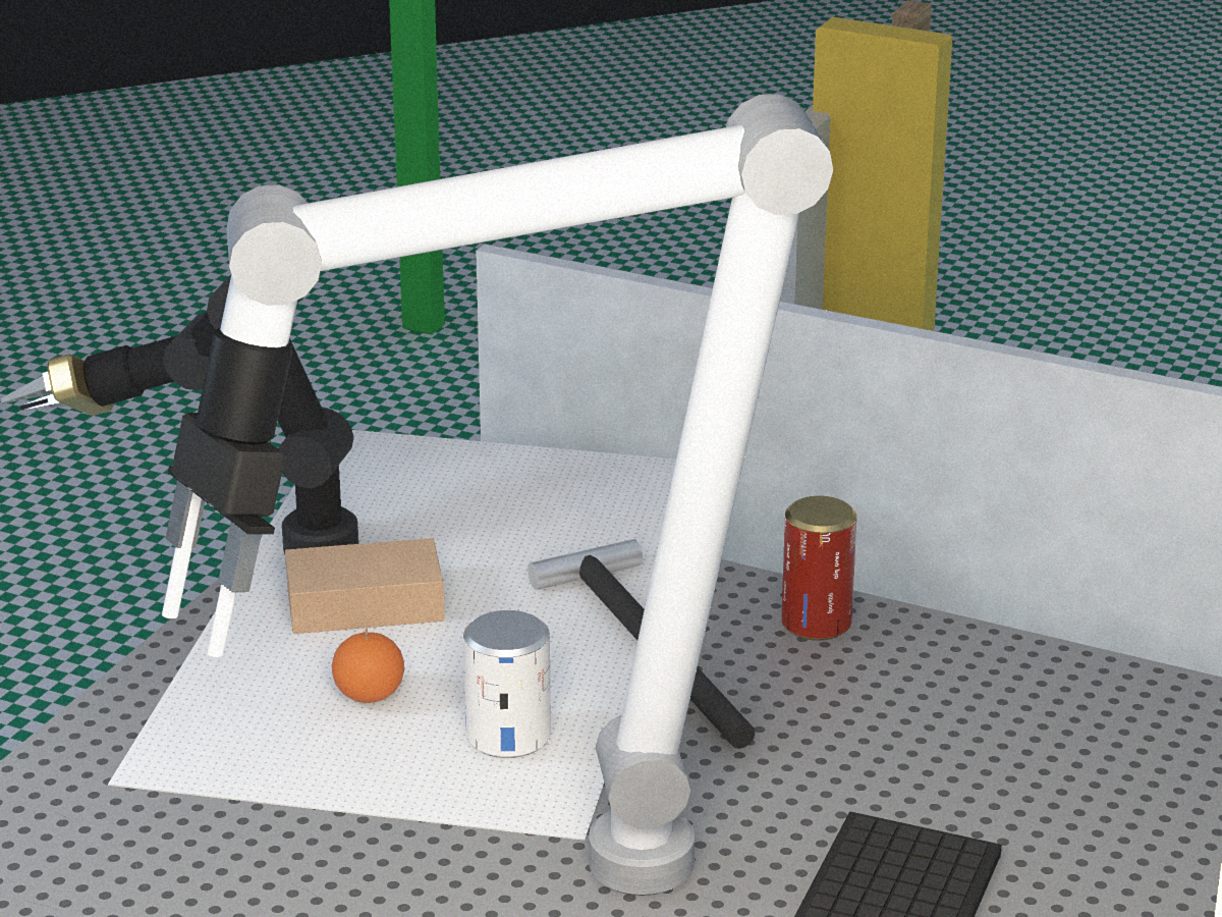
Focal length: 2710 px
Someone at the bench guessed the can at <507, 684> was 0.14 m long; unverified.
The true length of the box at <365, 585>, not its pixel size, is 0.14 m.
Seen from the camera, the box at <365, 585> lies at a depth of 2.52 m.
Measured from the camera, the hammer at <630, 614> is 2.52 m away.
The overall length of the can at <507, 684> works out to 0.13 m.
